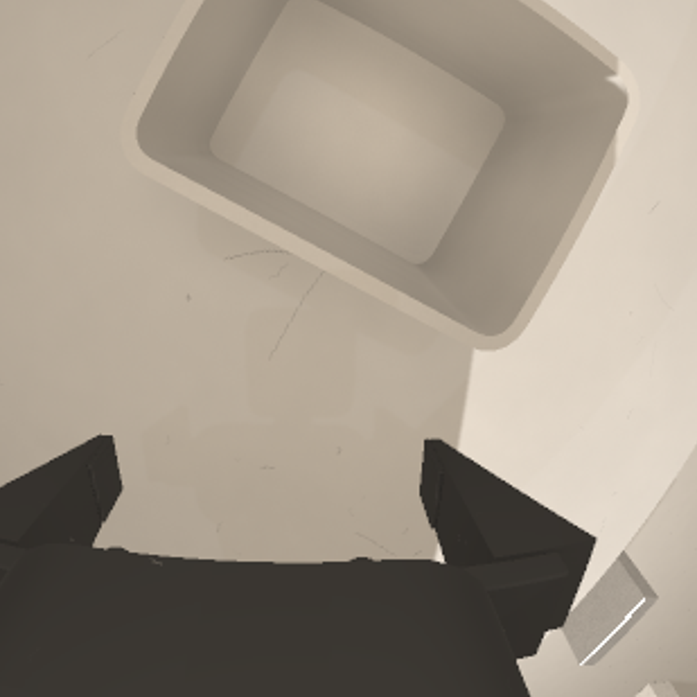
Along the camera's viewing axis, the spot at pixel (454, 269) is 15.9 cm out.
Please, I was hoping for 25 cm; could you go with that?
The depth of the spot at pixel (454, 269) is 15.9 cm.
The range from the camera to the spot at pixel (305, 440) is 21.5 cm.
